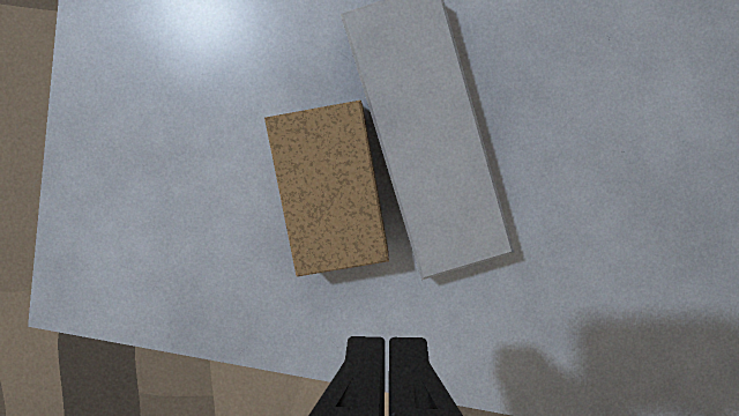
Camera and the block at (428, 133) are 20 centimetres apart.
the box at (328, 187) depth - 20 centimetres.
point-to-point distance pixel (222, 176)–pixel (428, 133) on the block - 10 centimetres.
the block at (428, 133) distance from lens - 20 centimetres.
